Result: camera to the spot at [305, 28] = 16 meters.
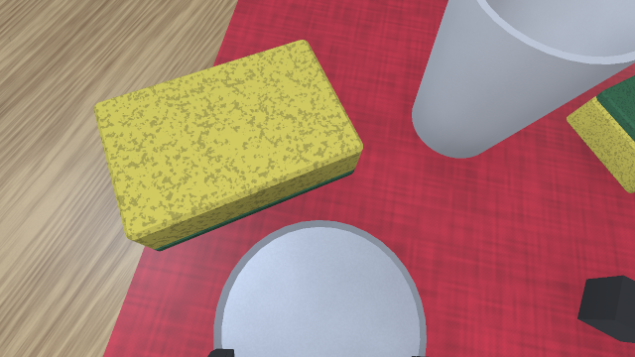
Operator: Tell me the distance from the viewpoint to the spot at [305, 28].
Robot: About 0.23 meters, going by the photo. Is 16 meters a typo?
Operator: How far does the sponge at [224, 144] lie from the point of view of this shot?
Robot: 0.16 meters
